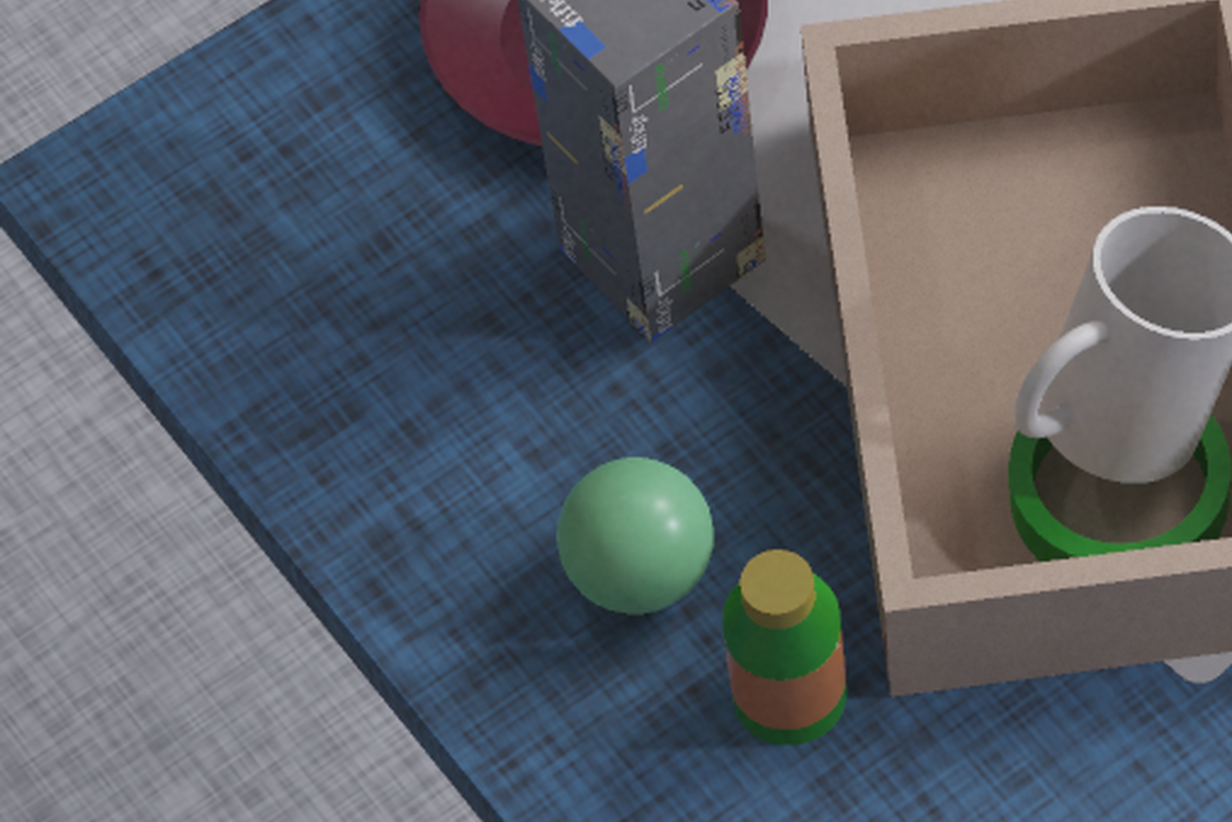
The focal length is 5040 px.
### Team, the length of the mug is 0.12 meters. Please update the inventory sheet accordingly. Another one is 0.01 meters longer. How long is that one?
0.13 meters

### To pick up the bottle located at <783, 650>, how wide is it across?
~0.05 meters

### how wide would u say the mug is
~0.07 meters

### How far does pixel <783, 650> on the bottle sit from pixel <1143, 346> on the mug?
~0.2 meters

